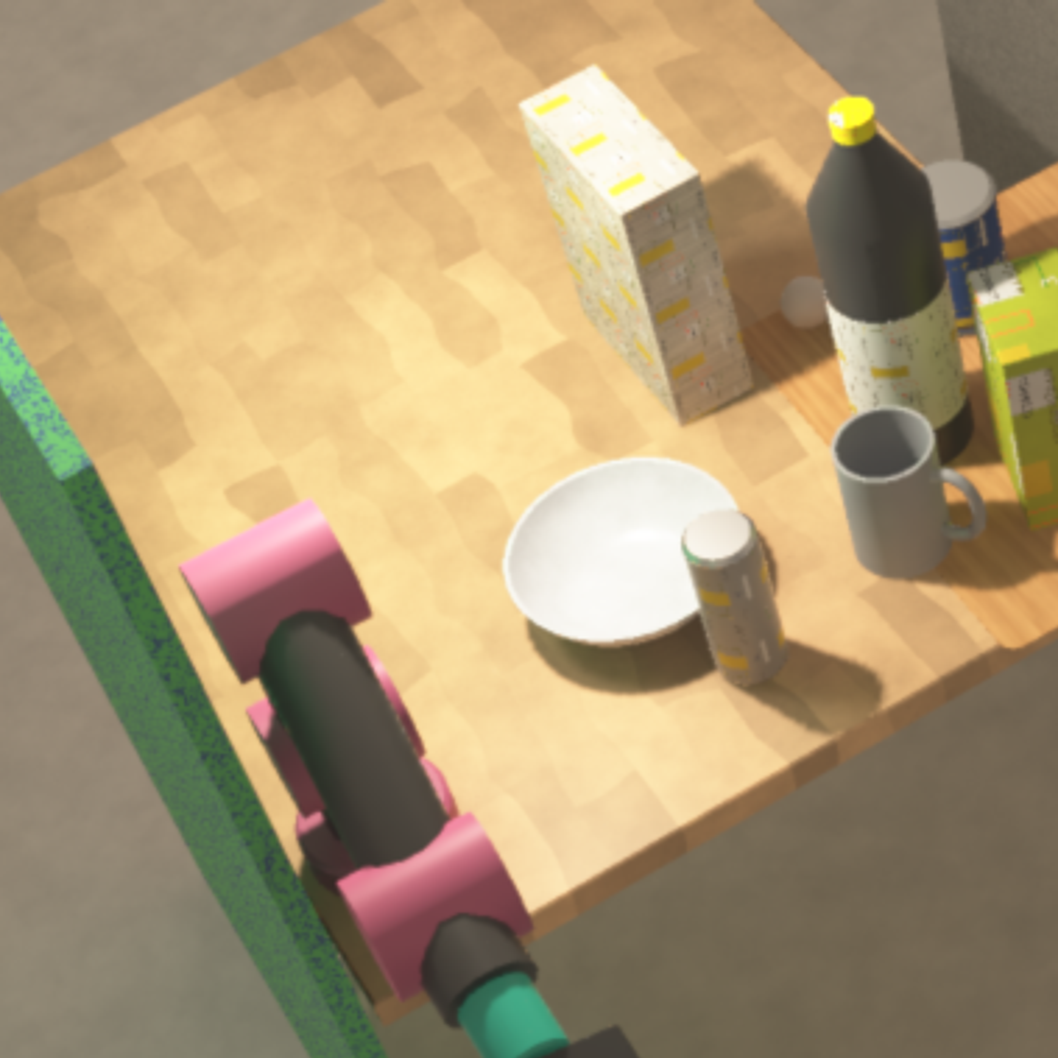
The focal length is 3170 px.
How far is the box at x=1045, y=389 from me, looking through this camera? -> about 2.17 m
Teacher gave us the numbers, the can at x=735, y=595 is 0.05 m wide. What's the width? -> 0.05 m
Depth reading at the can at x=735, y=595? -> about 2.09 m
